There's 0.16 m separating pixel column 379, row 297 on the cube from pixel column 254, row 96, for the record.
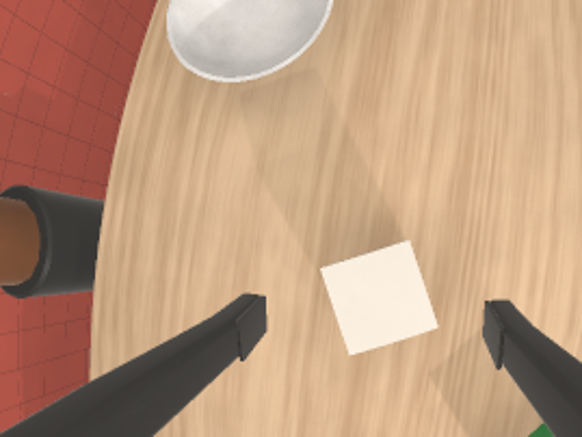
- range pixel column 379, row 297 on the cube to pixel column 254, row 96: 0.16 m
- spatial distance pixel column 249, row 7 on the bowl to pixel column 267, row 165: 0.118 m
